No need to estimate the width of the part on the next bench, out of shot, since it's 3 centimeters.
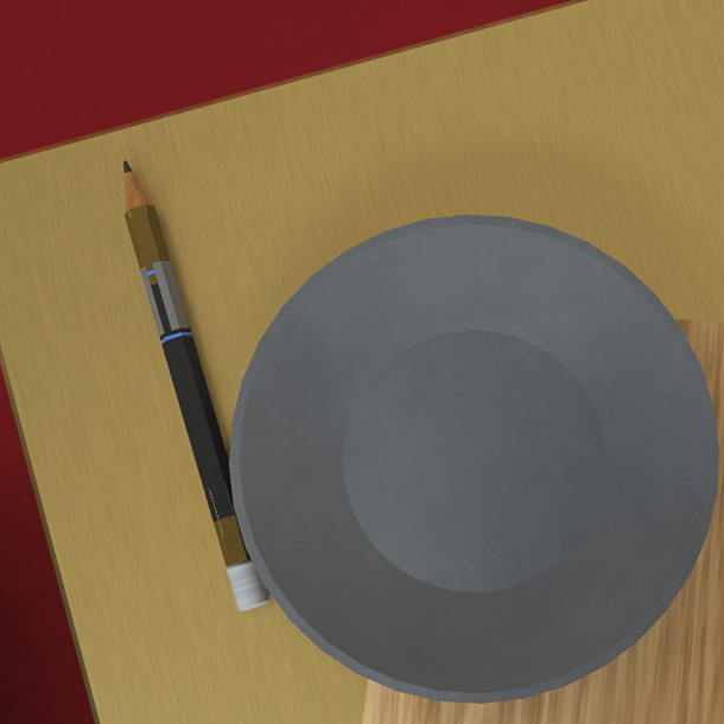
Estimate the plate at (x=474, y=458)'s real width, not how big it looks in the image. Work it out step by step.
Distance from the camera ≈ 46.2 cm
Edges: (255, 568), (692, 350)
Apparent size = √((692 − 255)² + (568 − 350)²) = 488 px
Focal length ≈ 1570 px
Real size = distance from the camera × apparent size ÷ focal length = 46.2 × 488 ÷ 1570 = 14.4 cm
